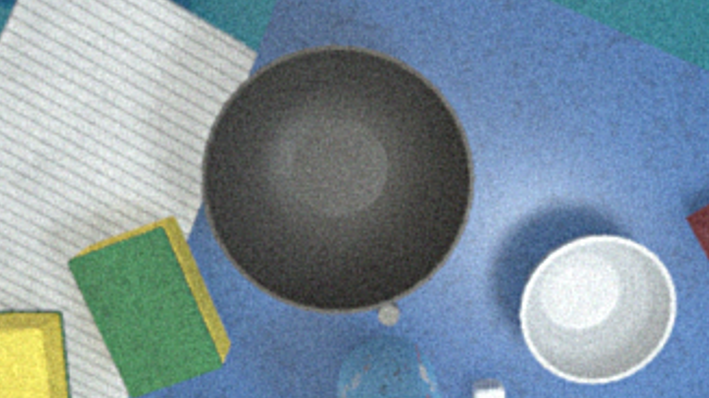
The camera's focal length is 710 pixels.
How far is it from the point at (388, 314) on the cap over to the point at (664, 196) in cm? 22.2 centimeters
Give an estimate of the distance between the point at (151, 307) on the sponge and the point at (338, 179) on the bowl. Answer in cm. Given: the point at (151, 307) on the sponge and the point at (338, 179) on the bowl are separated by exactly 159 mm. 15.9 centimeters
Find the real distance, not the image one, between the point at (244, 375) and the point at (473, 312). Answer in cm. 18.3 centimeters
